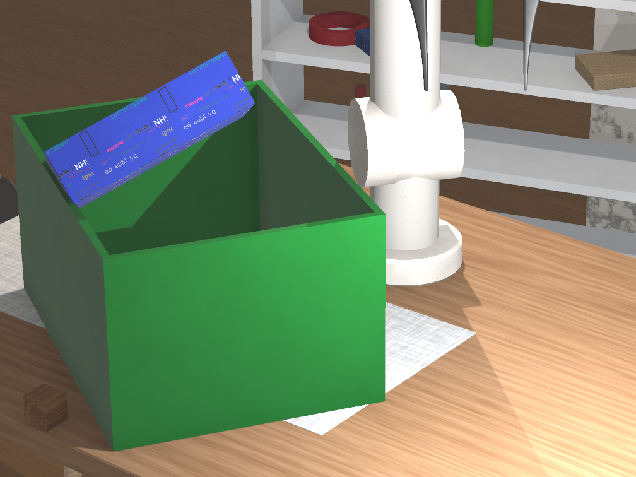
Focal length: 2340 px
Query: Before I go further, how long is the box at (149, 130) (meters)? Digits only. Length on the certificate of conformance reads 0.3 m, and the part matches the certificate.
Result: 0.3
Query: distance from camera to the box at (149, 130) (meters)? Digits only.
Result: 3.35
